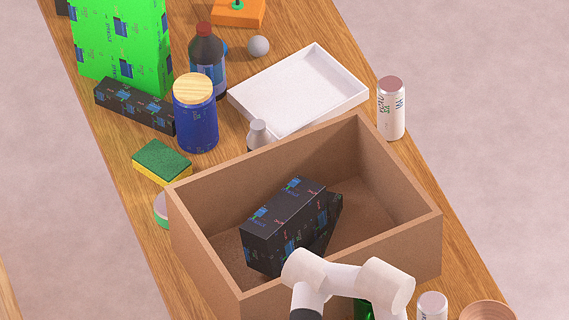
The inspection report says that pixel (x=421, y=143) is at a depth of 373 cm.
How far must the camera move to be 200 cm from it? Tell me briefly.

That would be 173 cm.

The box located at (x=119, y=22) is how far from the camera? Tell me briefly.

298 cm.

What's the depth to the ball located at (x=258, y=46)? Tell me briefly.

The camera is 311 cm from the ball located at (x=258, y=46).

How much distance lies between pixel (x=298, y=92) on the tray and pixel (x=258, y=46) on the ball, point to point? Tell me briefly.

11 cm

